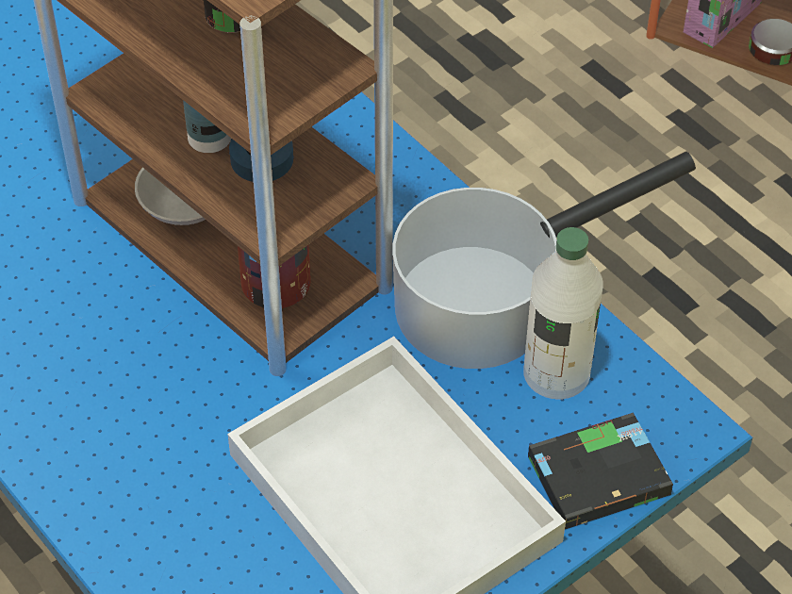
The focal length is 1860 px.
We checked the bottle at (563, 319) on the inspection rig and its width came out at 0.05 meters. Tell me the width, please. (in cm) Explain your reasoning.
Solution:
Real size ≈ 5.0 cm (as stated)
So the width is 5.0 cm.
